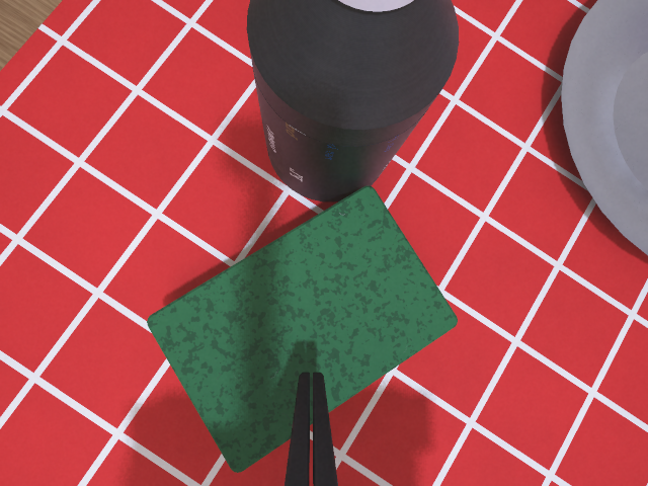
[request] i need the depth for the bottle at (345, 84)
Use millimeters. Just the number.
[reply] 105
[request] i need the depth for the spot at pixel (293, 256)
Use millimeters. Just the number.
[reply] 171
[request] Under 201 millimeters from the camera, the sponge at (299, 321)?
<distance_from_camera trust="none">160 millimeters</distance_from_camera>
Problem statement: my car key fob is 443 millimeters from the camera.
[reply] Yes.
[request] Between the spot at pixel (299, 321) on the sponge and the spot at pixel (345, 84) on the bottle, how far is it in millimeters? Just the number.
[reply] 98
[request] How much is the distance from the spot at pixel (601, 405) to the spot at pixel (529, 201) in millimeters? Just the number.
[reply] 107
